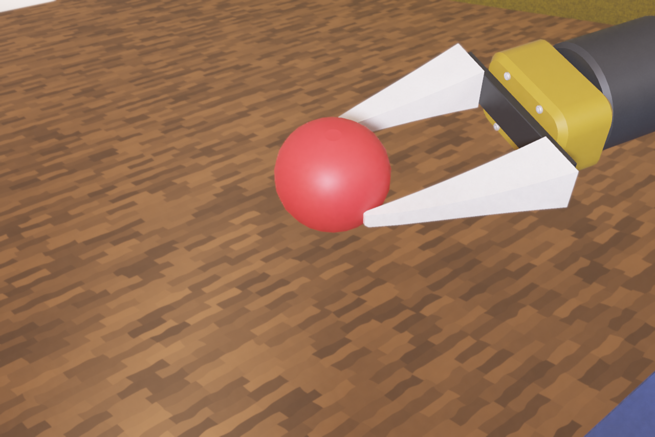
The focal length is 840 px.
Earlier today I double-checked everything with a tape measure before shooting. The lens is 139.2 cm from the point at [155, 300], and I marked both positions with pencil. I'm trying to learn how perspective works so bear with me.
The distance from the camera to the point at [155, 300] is 139.2 cm.
